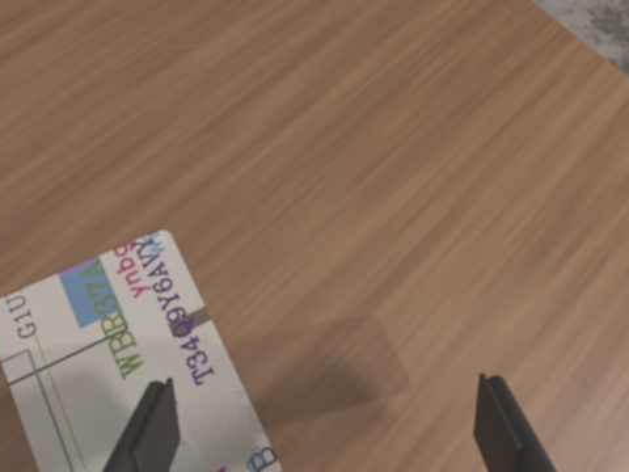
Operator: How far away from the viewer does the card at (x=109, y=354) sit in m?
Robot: 0.14 m, roughly.
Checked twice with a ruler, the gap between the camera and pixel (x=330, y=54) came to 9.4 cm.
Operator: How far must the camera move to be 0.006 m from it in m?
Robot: That would be 0.088 m.
